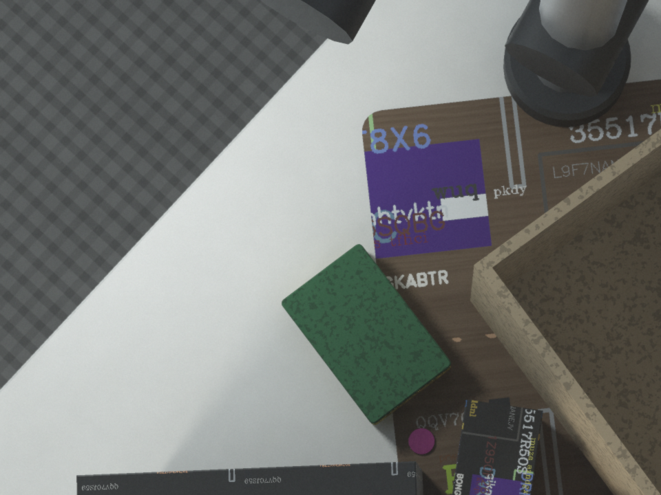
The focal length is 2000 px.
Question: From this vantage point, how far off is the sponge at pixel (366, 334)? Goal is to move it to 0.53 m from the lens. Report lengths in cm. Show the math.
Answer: True size ≈ 11.1 cm
Edge pixels: (319, 272), (413, 396)
Apparent size = √((413 − 319)² + (396 − 272)²) = 156 px
Distance = focal length × true size / apparent size = 2000 × 11.1 / 156 = 142.3 cm
